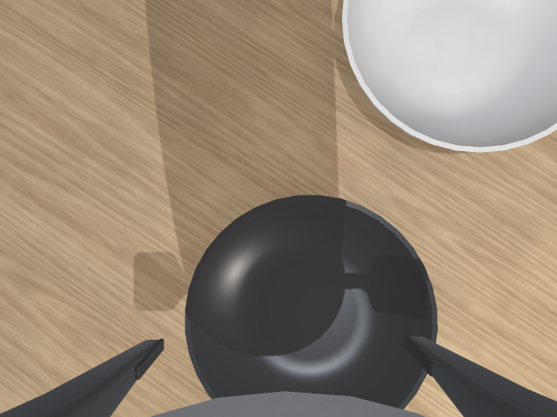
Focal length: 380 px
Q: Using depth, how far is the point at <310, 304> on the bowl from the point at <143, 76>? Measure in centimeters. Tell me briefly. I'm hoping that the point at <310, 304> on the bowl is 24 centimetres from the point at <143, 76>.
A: Approximately 19.2 centimetres.
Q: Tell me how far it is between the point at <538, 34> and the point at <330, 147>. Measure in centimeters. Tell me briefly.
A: 14.9 centimetres or so.
